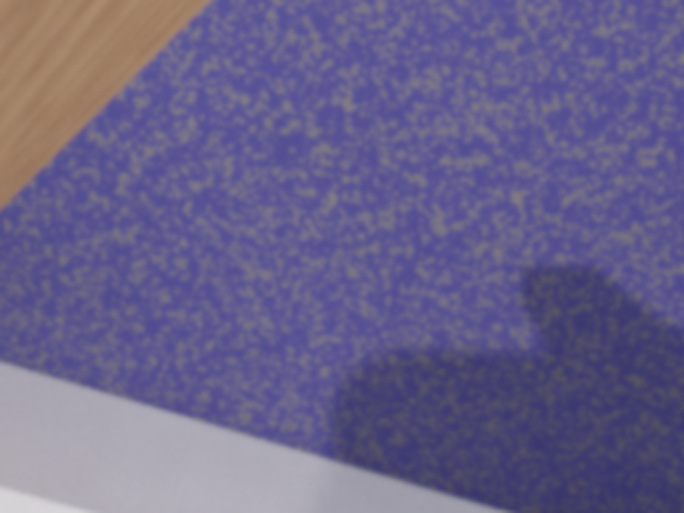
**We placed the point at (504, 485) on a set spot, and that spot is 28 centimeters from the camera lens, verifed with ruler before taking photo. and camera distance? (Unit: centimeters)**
28

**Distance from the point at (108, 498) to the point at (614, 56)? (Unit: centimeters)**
13.6

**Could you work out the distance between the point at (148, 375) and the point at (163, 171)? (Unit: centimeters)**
5.3

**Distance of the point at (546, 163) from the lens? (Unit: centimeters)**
23.5

